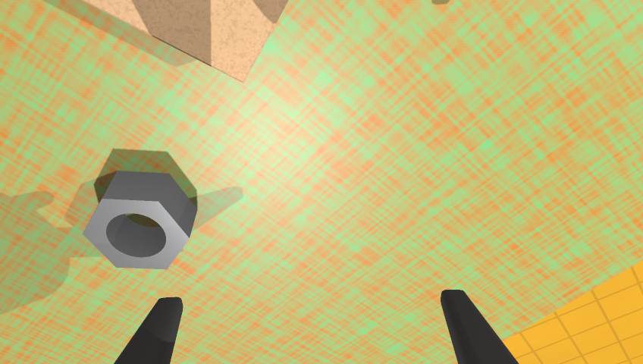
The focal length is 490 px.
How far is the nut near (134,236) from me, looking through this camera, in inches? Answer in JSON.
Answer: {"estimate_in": 8.8}
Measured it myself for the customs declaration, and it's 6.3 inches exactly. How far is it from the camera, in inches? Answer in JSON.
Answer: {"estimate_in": 6.3}
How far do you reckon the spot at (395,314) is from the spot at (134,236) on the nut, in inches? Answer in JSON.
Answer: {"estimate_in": 4.1}
